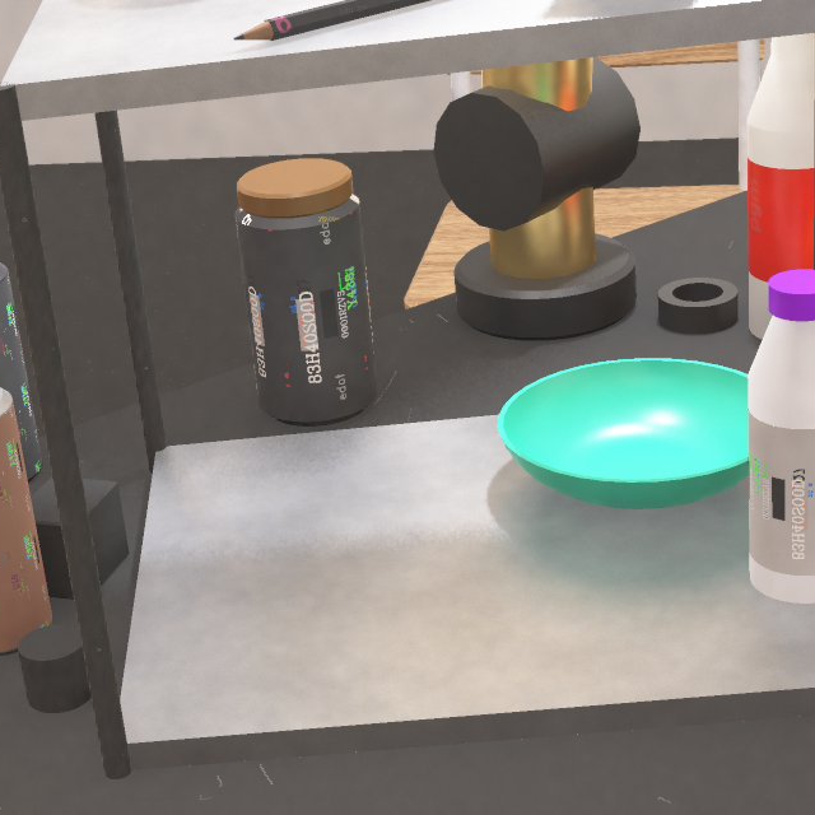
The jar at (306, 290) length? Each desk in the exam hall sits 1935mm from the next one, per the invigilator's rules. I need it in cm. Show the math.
Depth ≈ 117.5 cm
Endpoints: (292, 159), (318, 425)
Apparent span = √((318 − 292)² + (425 − 159)²) = 267 px
Focal length ≈ 1940 px
Real span = depth × apparent span ÷ focal length = 117.5 × 267 ÷ 1940 = 16.2 cm
